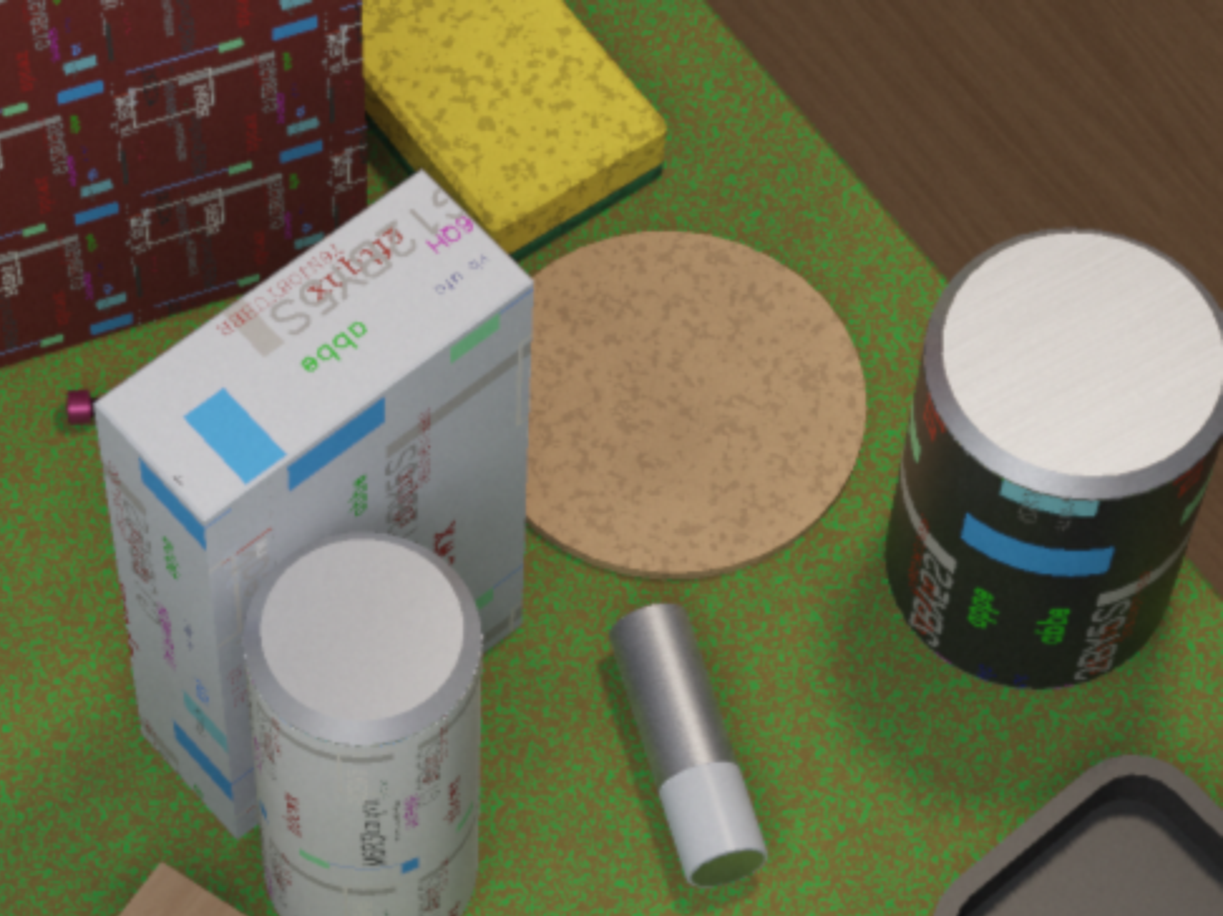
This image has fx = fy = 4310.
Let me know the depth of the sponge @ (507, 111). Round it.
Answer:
115cm
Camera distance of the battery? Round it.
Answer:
107cm
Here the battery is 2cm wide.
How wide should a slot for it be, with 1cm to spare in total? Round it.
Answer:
3cm
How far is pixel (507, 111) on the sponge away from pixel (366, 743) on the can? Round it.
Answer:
25cm
